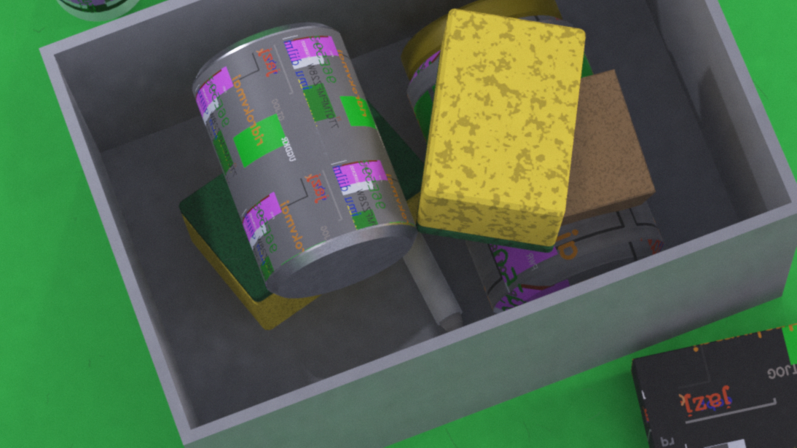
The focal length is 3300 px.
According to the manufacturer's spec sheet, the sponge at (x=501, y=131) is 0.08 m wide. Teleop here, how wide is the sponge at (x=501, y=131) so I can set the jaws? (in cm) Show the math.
Physical size ≈ 8.0 cm (your figure)
Answer: 8.0 cm
